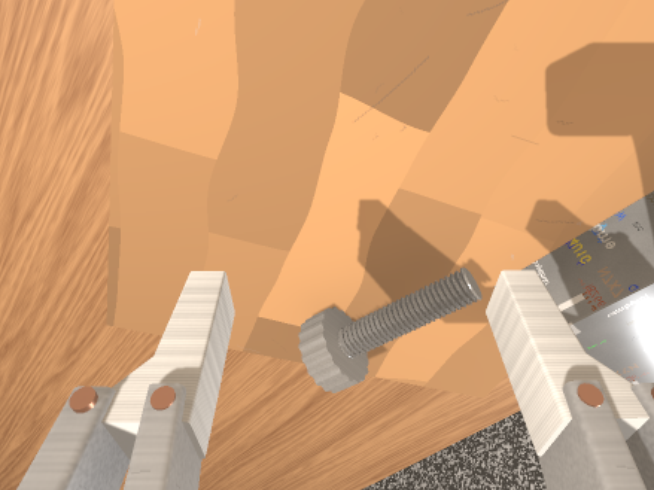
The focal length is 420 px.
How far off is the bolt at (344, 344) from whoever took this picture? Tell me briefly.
Close to 25.9cm.
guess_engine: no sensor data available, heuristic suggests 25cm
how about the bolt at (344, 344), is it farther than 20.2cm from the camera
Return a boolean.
True
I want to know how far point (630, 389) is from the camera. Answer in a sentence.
I'd estimate 8.7cm.
